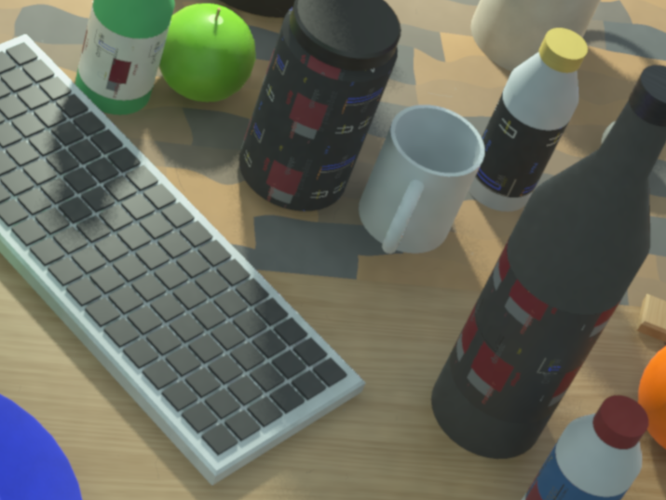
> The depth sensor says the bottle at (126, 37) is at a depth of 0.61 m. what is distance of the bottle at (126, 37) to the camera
0.61 m
